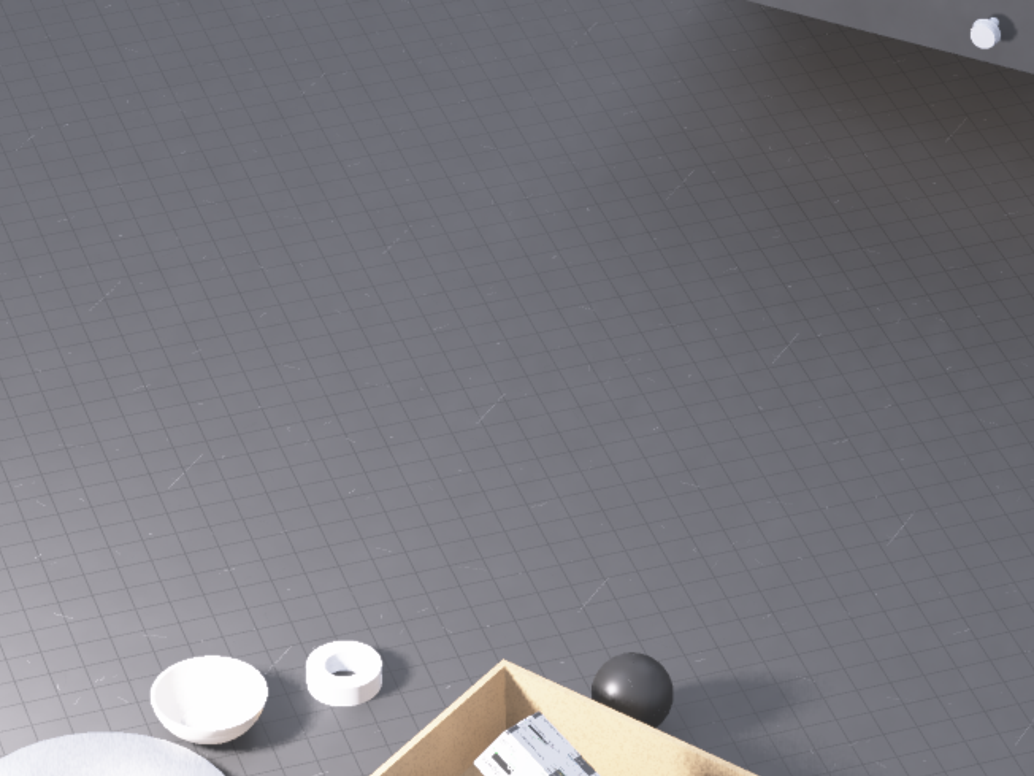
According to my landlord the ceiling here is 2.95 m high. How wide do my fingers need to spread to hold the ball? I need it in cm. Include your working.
Depth ~ 376.7 cm
Endpoints: (600, 668), (672, 701)
Size in pixels = sqrt((672 - 600)**2 + (701 - 668)**2) = 79 px
Focal length ~ 4710 px
Physical size = depth * size in pixels / focal length = 376.7 * 79 / 4710 = 6.3 cm
